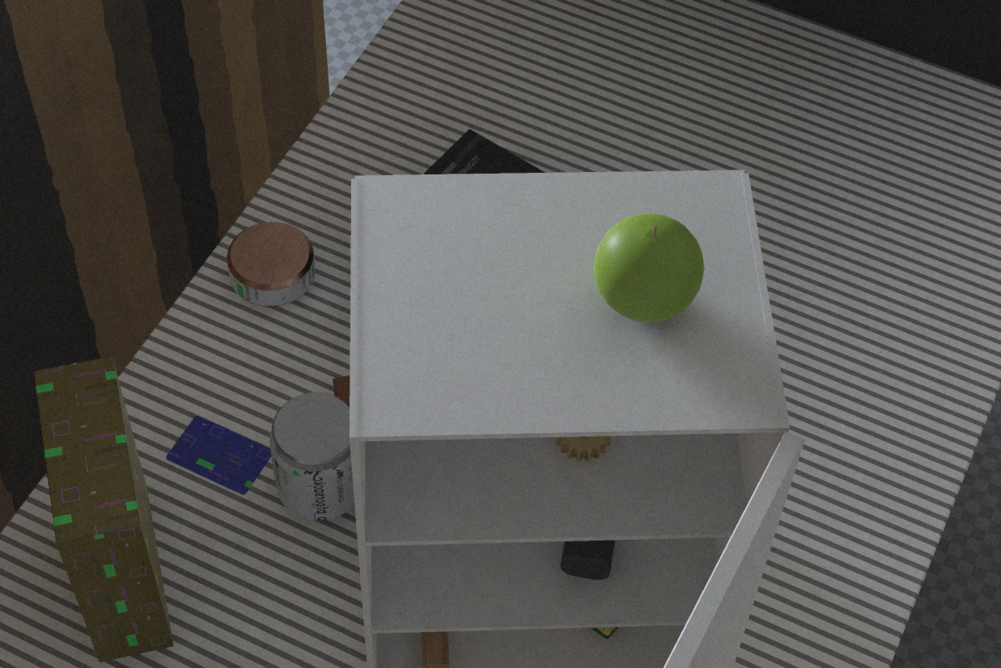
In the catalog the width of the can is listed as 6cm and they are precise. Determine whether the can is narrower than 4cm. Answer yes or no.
no
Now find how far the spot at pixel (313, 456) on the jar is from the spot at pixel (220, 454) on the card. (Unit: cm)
It comes to 11cm.
